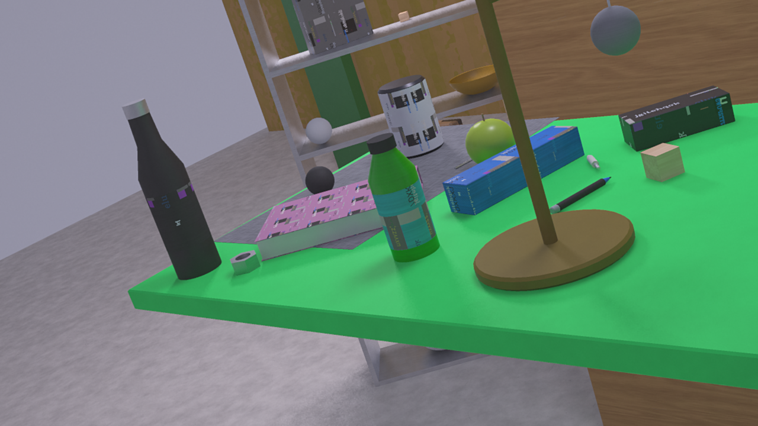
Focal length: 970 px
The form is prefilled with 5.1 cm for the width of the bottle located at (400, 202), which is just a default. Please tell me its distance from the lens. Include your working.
True span ≈ 5.2 cm
Edge pixels: (375, 204), (422, 189)
Span in the image = √((422 − 375)² + (204 − 189)²) = 49 px
Distance = focal length × true span / span in the image = 970 × 5.2 / 49 = 102.9 cm
